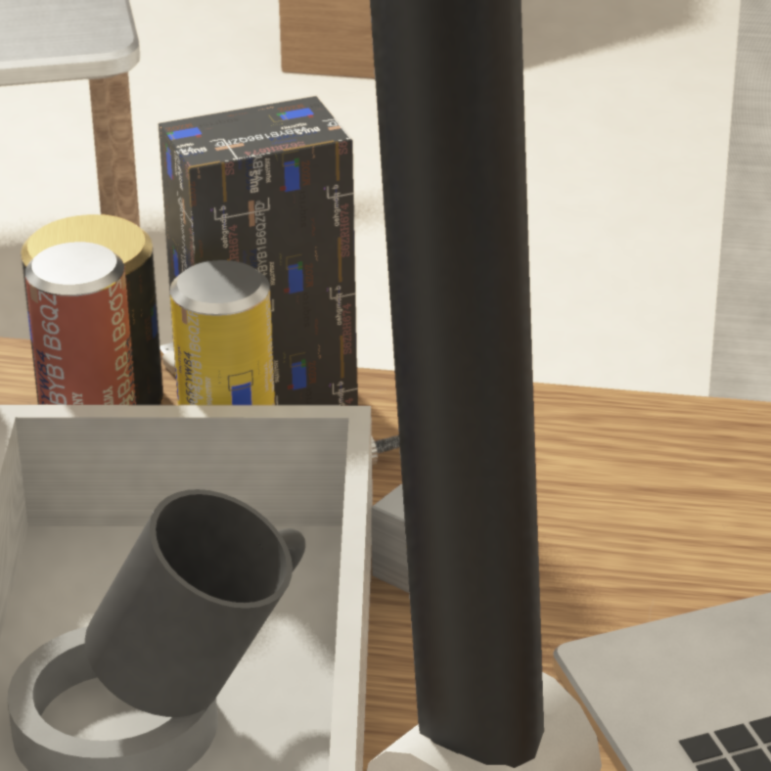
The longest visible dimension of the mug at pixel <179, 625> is 4.3 inches.
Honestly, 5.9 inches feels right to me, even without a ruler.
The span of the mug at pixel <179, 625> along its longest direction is 4.3 inches.
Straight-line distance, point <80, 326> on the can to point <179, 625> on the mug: 9.7 inches.
